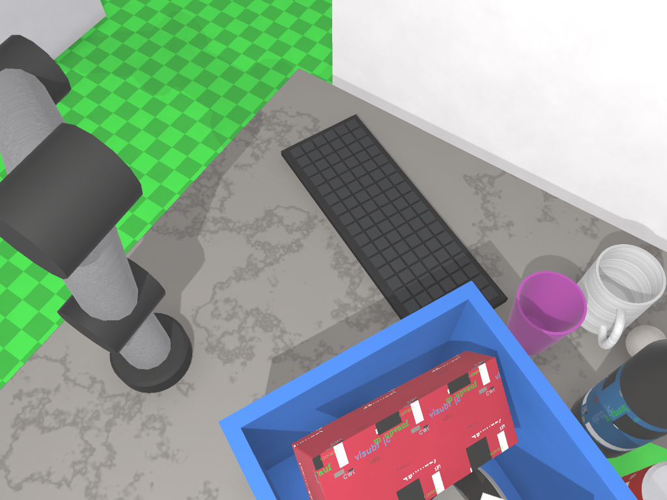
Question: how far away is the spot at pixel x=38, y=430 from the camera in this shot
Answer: 73.9cm

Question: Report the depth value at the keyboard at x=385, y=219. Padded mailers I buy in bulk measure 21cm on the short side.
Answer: 85.7cm

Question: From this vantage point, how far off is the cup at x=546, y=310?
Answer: 77.7cm

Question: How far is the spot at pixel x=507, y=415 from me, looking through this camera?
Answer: 55.7cm

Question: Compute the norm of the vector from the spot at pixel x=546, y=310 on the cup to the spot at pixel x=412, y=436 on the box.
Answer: 34.1cm

